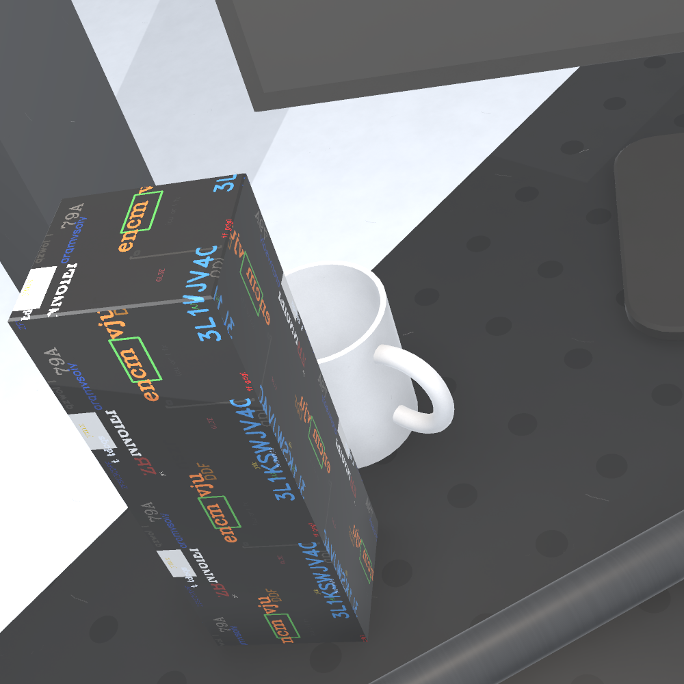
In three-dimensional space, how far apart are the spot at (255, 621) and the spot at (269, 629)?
0.3 inches
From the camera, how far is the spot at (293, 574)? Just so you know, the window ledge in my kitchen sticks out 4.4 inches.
17.5 inches
